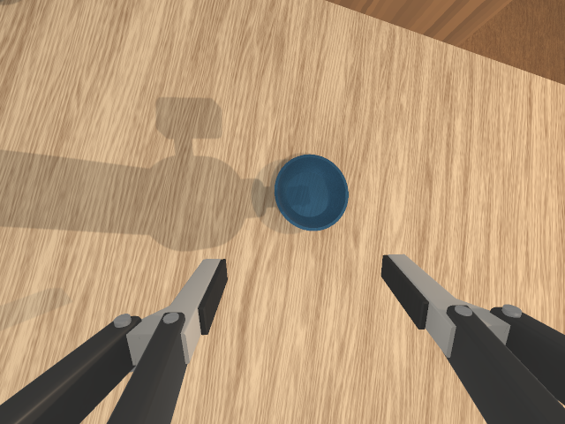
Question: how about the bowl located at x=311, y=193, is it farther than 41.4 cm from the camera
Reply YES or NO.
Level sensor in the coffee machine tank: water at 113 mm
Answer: NO

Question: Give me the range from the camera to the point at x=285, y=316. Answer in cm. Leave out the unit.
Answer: 25.7

